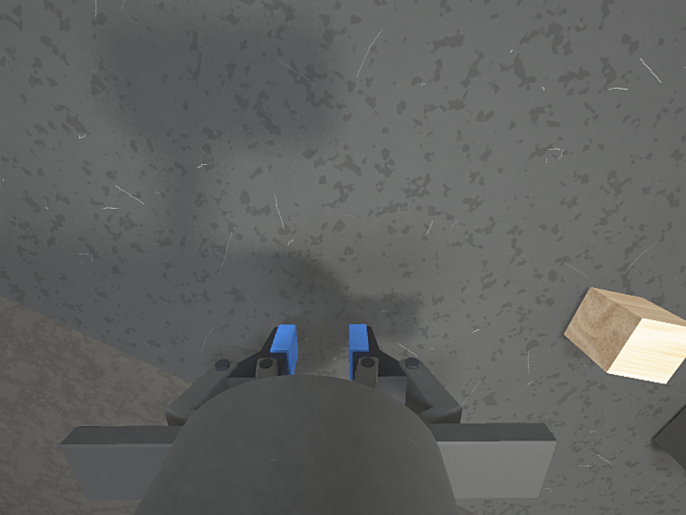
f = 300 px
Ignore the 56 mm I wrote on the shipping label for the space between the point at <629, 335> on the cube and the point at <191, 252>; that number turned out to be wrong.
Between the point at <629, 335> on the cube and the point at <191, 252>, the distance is 192 mm.
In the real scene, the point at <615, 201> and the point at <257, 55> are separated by 159 mm, point to point.
